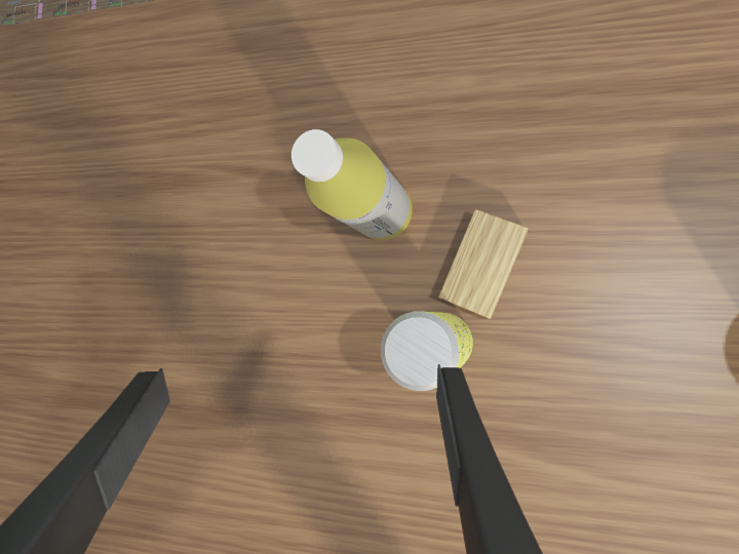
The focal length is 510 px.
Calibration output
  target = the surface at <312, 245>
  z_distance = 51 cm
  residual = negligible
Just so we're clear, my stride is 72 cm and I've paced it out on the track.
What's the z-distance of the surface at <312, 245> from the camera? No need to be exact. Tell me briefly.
It's 51 cm.

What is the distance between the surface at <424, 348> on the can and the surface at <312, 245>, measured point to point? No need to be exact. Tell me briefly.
I get 21 cm.

